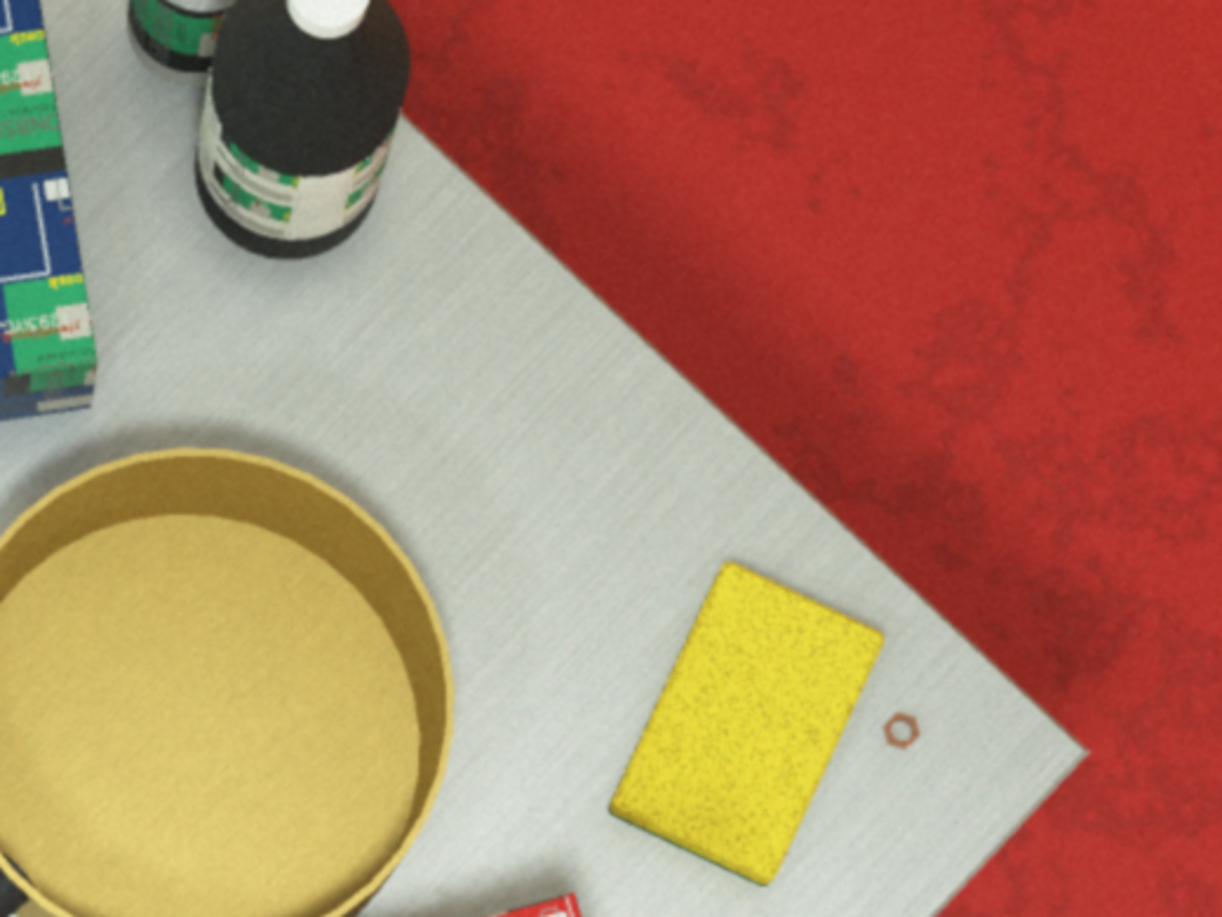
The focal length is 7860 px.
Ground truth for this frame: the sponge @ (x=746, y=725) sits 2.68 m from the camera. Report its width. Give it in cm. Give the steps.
Distance from the camera ≈ 268.0 cm (as stated)
Edges: (666, 686), (828, 762)
Apparent span = sqrt((828 - 666)^2 + (762 - 686)^2) = 179 px
Physical span = distance from the camera * apparent span / focal length = 268.0 * 179 / 7860 = 6.1 cm
